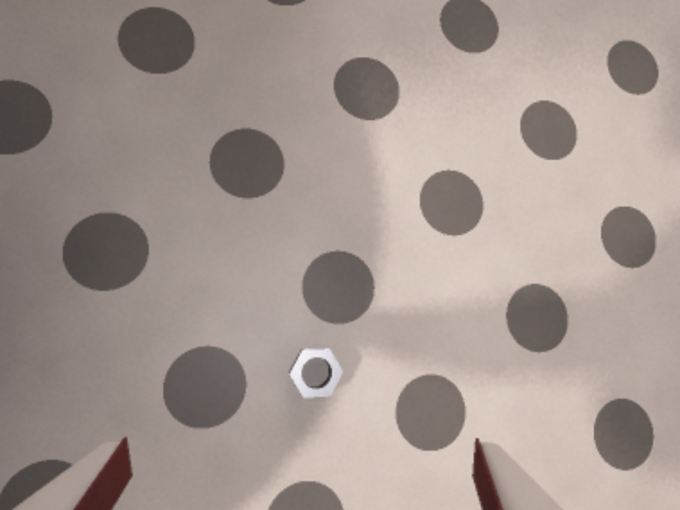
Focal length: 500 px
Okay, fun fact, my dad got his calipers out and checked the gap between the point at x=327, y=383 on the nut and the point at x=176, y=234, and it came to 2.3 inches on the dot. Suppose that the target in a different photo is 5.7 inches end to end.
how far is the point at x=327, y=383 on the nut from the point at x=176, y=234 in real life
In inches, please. 2.3 inches
